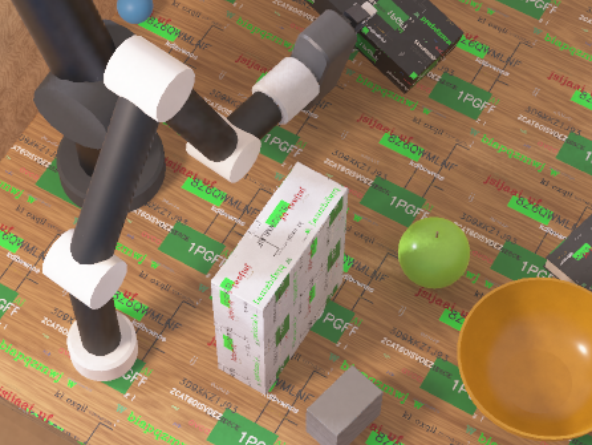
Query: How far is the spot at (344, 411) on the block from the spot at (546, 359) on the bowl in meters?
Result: 0.24
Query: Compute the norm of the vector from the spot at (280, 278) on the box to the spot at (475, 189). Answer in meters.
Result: 0.37
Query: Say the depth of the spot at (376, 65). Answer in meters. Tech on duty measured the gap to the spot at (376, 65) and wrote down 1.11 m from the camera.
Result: 1.11
